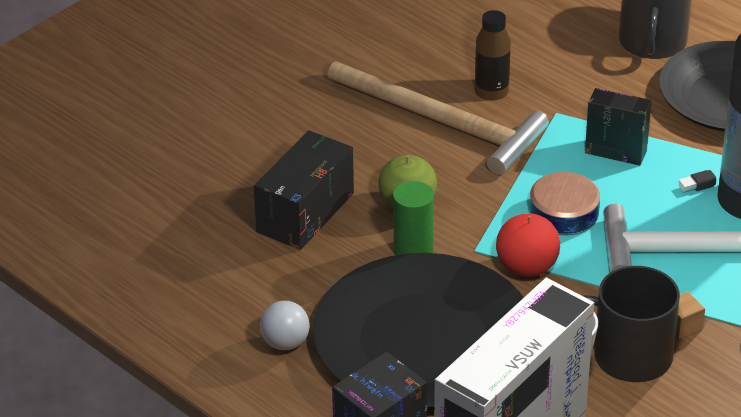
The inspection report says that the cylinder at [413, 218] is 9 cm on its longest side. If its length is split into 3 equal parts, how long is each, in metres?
0.03 m.

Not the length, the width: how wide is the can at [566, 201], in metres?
0.09 m.

